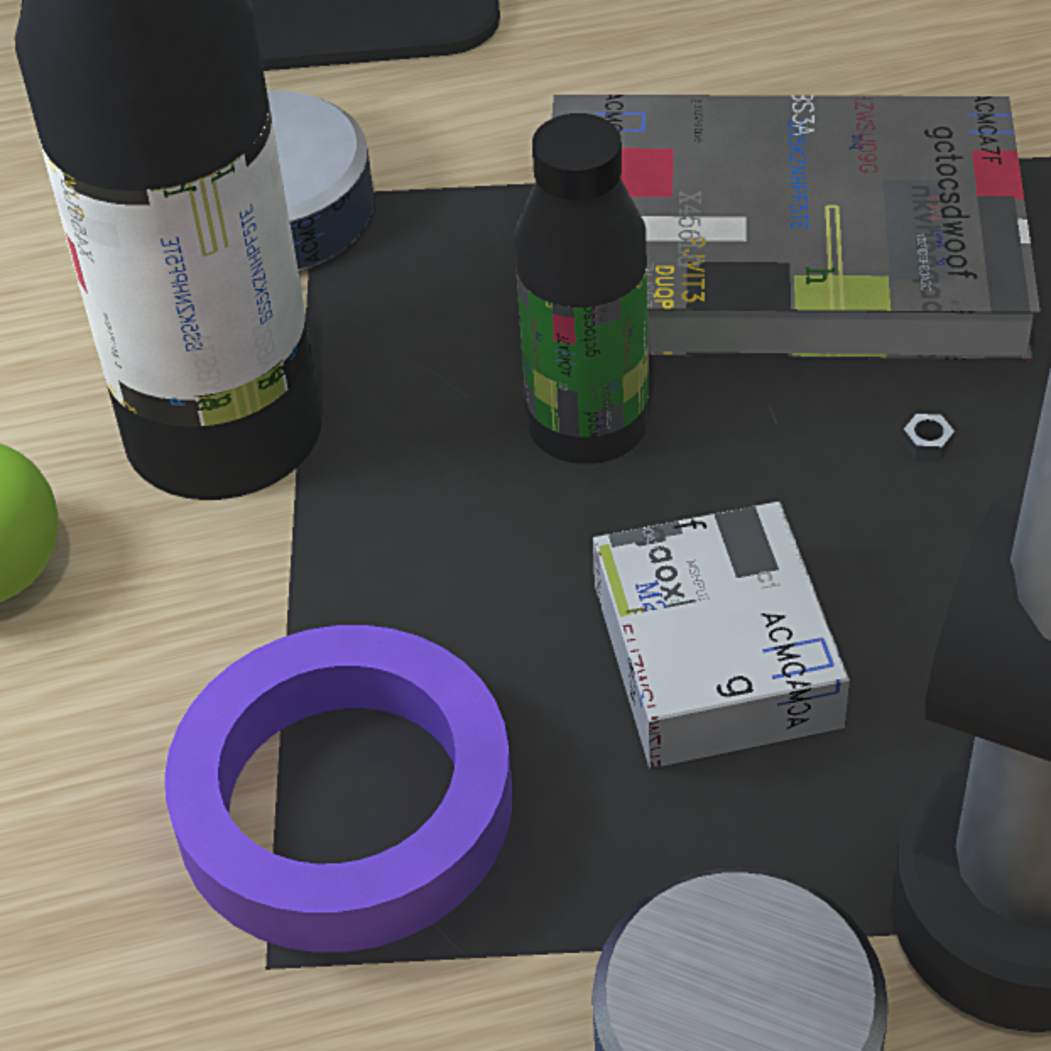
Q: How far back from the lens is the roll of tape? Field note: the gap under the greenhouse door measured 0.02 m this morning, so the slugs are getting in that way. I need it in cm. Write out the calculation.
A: Real size: about 10.7 cm
Endpoints: (172, 816), (508, 760)
Apparent size = sqrt((508 - 172)^2 + (816 - 760)^2) = 341 px
Focal length: about 2160 px
Distance = focal length * real size / apparent size = 2160 * 10.7 / 341 = 67.8 cm
